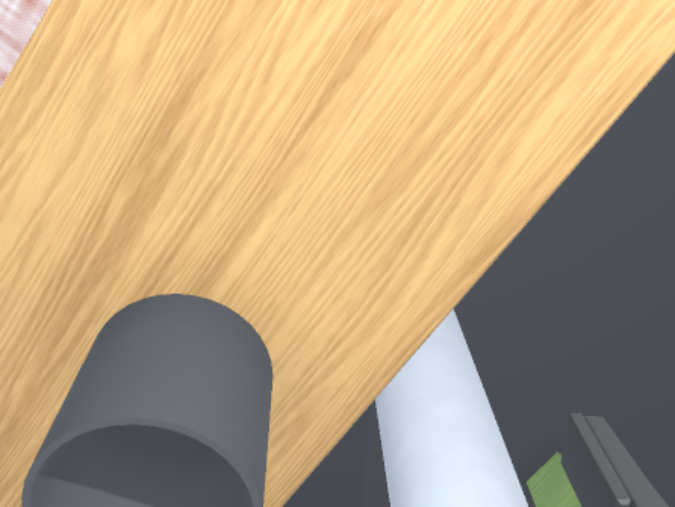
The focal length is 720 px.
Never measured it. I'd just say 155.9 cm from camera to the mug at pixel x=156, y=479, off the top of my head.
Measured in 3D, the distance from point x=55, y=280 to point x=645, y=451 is 152.5 cm.
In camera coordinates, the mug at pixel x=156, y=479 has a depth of 35 cm.
